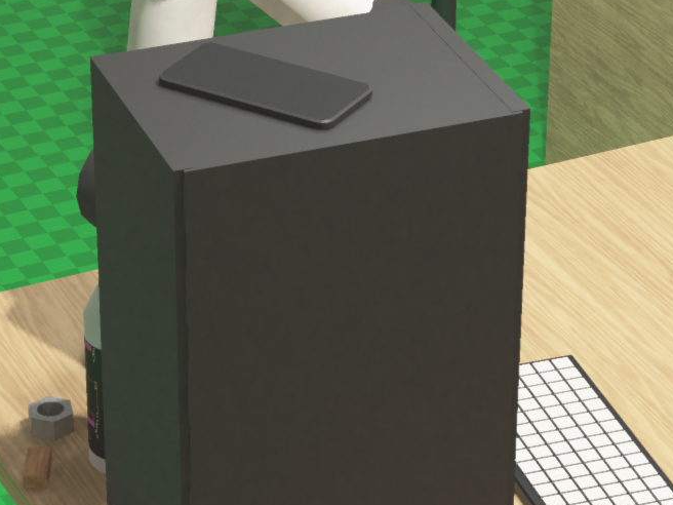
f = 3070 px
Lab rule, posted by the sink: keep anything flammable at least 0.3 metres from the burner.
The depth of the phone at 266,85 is 2.4 metres.
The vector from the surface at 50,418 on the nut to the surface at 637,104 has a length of 1.6 metres.
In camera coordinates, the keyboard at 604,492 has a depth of 2.7 metres.
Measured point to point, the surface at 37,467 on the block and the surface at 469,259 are 0.5 metres apart.
